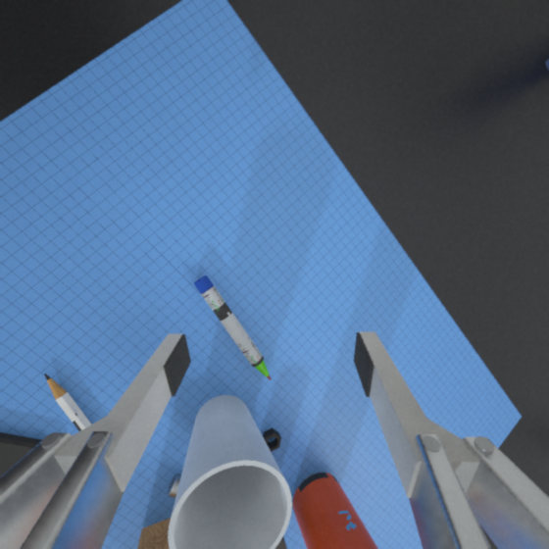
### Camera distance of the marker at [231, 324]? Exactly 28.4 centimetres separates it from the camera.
28.4 centimetres

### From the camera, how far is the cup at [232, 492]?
25 centimetres

